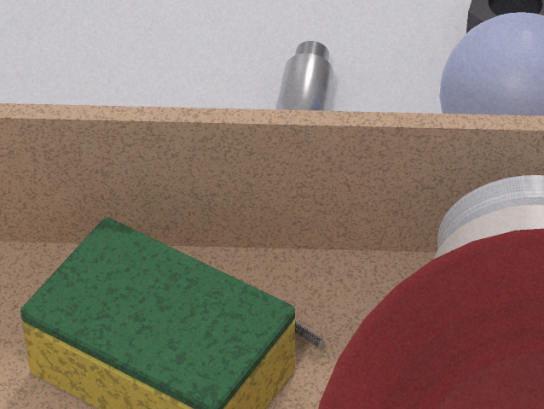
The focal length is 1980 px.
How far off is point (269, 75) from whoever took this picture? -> Point (269, 75) has a depth from the camera of 886 millimeters.
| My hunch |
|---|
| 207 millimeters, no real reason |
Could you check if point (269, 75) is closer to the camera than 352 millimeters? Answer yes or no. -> no
